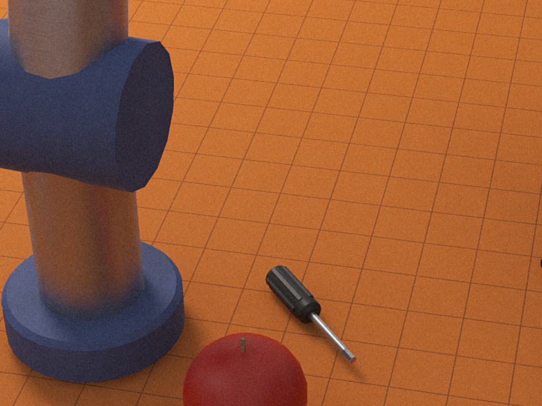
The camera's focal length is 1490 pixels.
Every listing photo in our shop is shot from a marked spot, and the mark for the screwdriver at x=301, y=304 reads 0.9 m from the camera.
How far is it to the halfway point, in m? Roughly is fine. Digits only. 0.45
